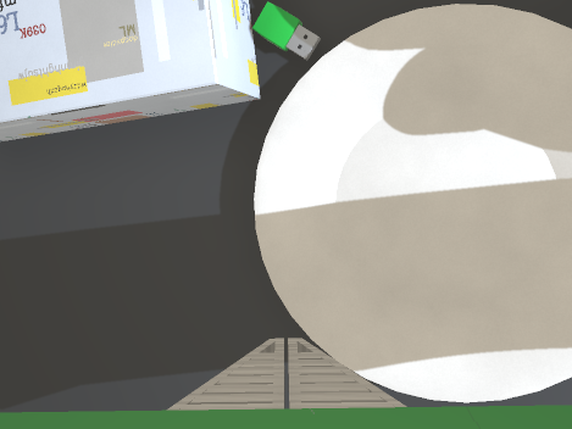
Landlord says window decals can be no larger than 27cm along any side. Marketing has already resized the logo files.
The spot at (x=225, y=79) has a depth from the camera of 18.7cm.
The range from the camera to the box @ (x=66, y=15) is 19.3cm.
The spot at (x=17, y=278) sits 28.7cm from the camera.
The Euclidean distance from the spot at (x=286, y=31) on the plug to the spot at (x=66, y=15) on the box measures 9.7cm.
